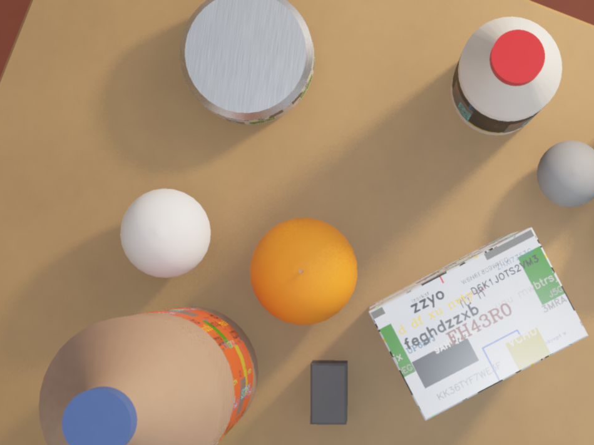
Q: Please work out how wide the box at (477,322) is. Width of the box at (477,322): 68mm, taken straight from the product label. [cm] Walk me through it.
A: True size = 6.8 cm (your figure)
There's nothing to calculate: the width is 6.8 cm.
